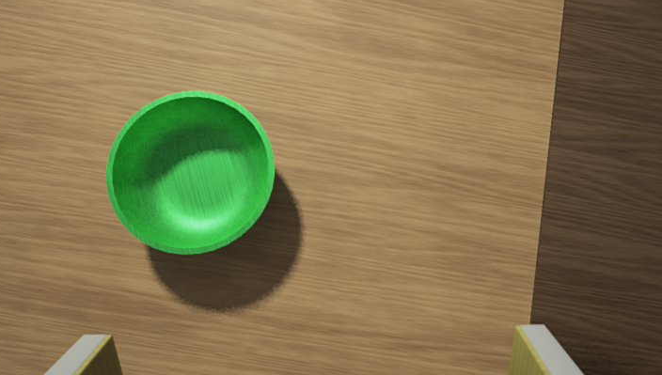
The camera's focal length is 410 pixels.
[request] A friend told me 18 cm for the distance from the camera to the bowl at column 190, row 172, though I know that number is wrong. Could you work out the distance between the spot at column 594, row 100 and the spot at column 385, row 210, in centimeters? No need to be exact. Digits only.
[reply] 93
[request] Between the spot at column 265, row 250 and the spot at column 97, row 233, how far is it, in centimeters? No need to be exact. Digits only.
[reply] 9
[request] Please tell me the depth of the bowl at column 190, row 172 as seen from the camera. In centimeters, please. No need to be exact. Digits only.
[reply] 23
